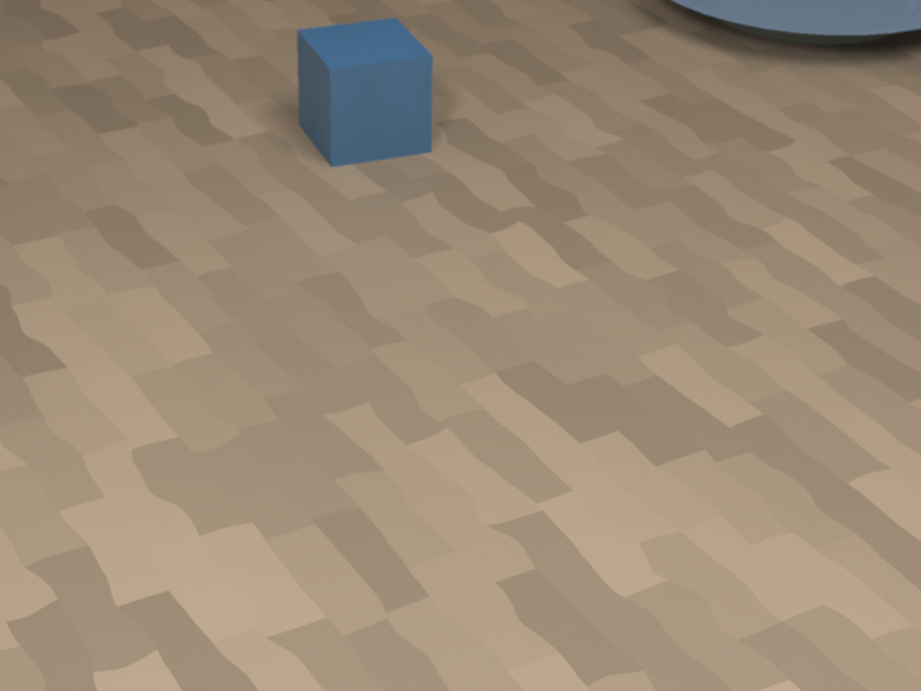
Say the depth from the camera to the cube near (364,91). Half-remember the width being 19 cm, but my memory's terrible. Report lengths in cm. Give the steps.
True size ≈ 6.2 cm
Opposite edges: (299, 100), (432, 83)
Size in the image = sqrt((432 - 299)^2 + (100 - 83)^2) = 134 px
Focal length ≈ 2100 px
Distance = focal length * true size / size in the image = 2100 * 6.2 / 134 = 97.2 cm
